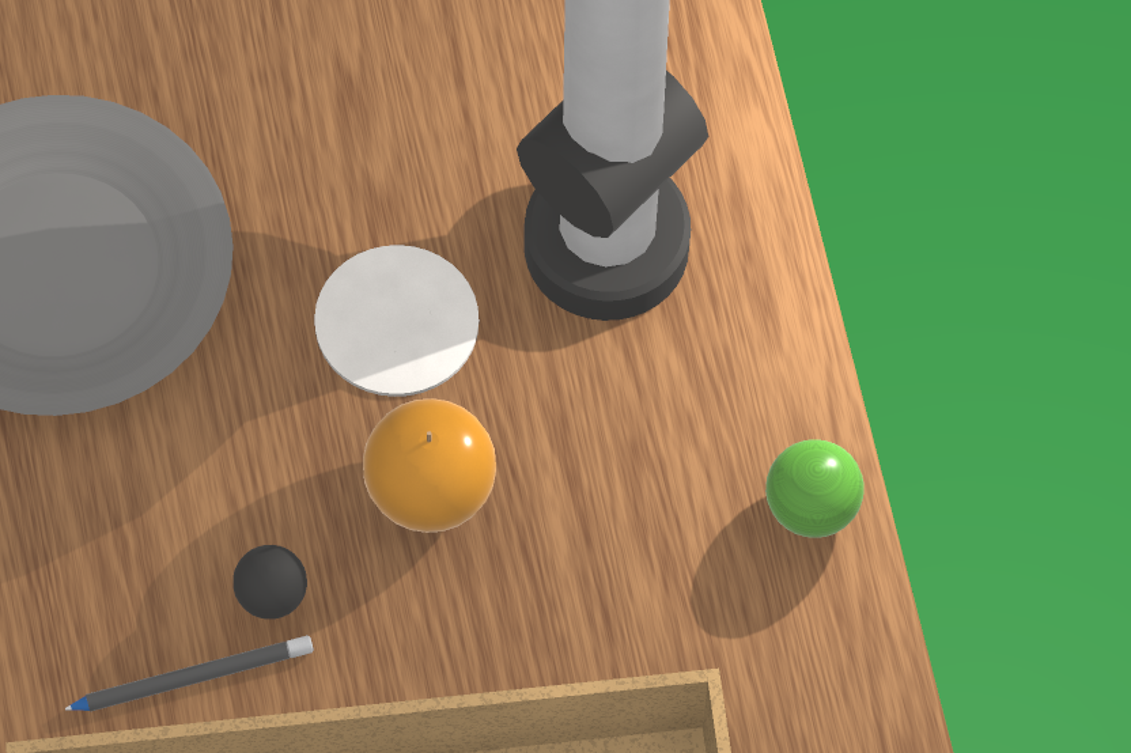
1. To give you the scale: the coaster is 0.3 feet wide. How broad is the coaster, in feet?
0.3 feet wide.
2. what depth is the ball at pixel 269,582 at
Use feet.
Depth: 9.4 feet.
